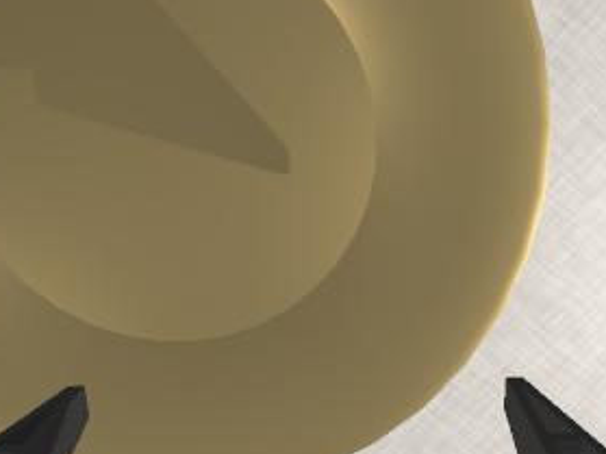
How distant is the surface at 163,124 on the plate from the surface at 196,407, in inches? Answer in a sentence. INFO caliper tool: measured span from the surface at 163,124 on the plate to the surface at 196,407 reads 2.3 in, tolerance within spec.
From the surface at 163,124 on the plate to the surface at 196,407 it is 2.3 in.

